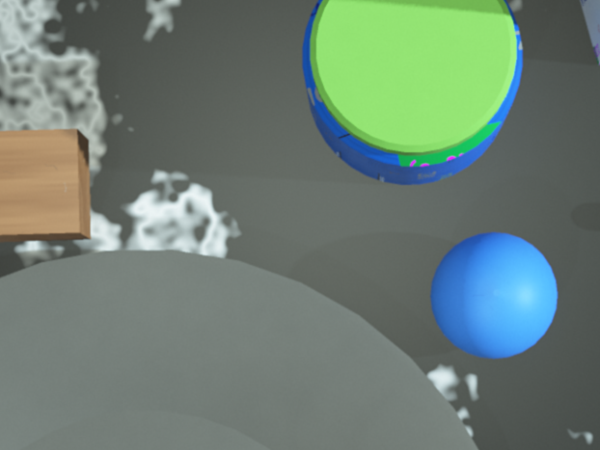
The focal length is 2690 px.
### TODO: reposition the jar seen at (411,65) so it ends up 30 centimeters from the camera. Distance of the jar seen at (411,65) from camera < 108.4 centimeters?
Yes

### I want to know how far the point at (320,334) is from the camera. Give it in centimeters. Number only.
91.5

